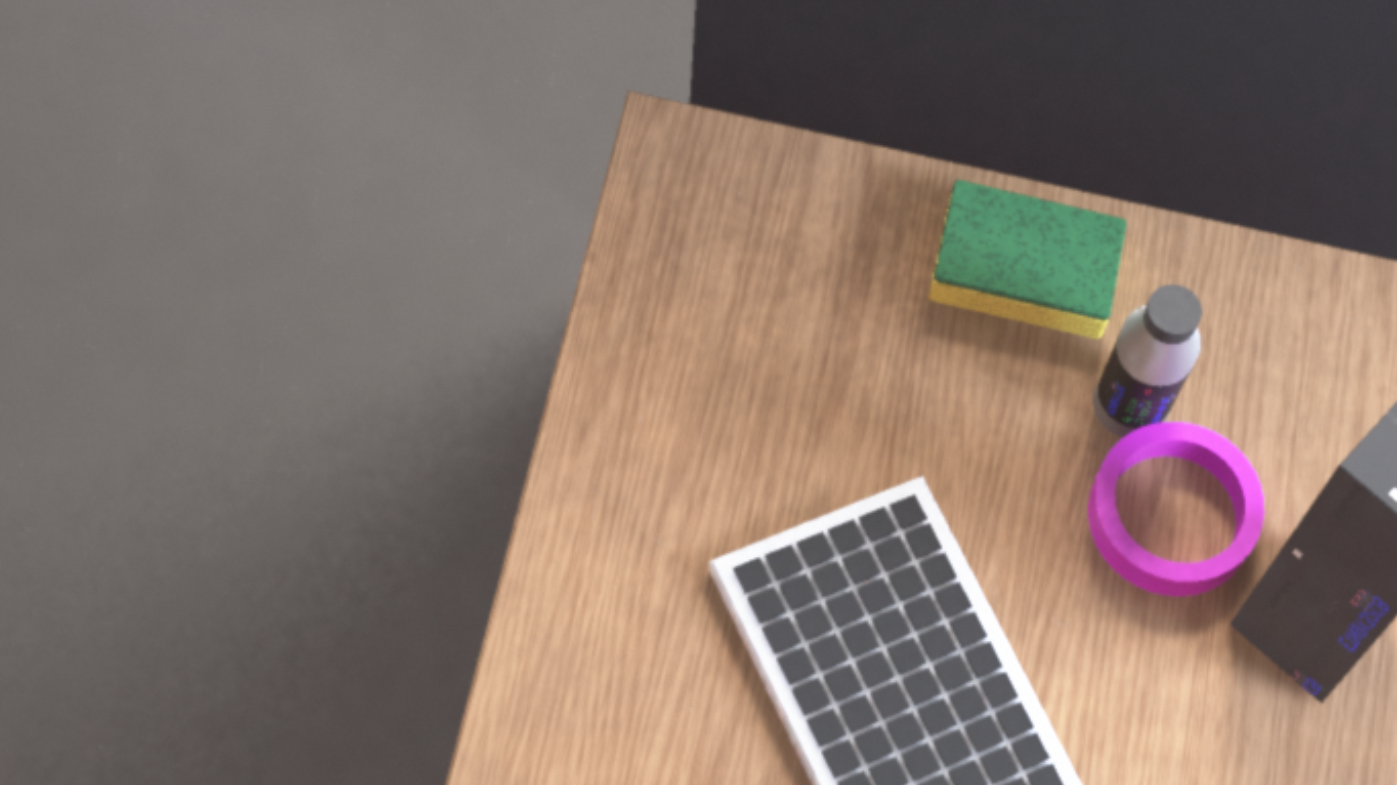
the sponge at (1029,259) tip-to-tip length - 0.1 m
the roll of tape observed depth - 1.41 m
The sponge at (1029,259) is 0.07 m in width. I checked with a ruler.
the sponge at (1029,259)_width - 0.07 m
